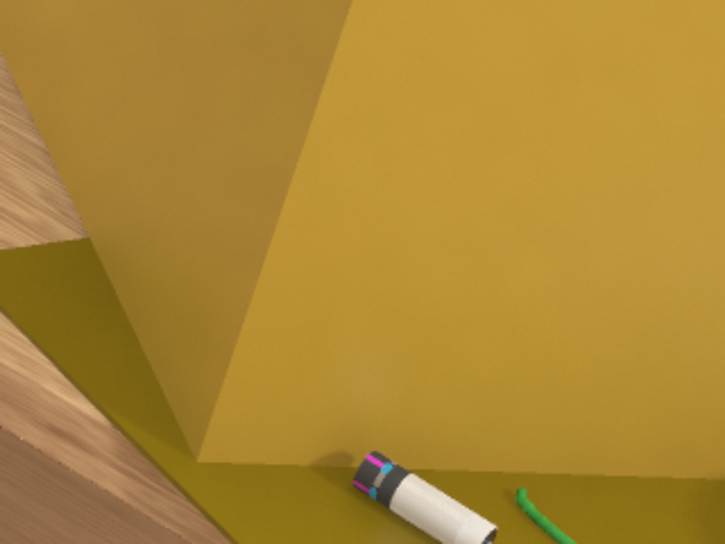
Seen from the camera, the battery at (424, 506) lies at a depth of 694 mm.
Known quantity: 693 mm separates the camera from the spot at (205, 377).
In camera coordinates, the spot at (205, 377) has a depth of 693 mm.
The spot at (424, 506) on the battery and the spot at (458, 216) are 99 mm apart.
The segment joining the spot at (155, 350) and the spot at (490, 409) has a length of 121 mm.
